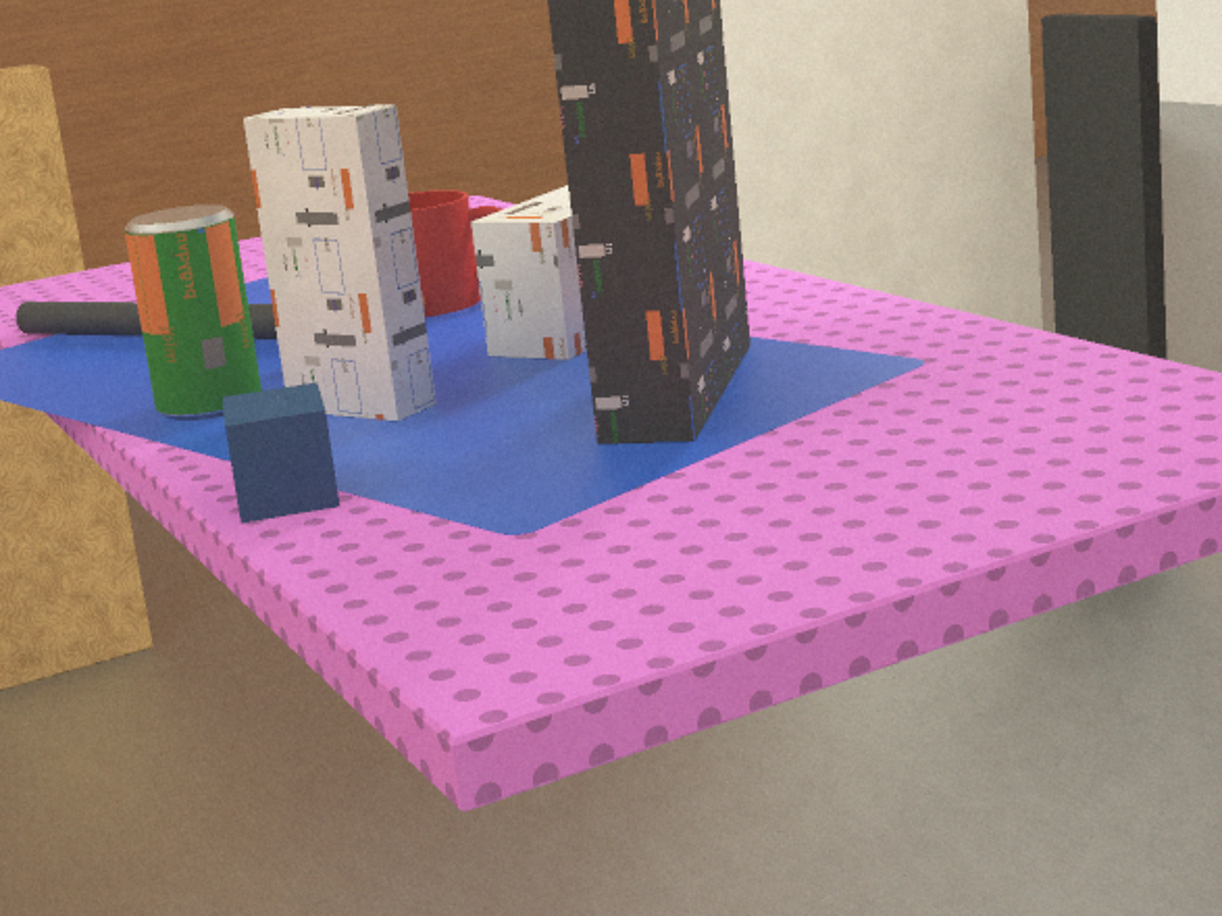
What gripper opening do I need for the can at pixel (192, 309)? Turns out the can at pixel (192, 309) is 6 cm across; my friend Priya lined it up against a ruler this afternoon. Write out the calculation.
True size ≈ 6.0 cm (from the question)
Answer: 6.0 cm
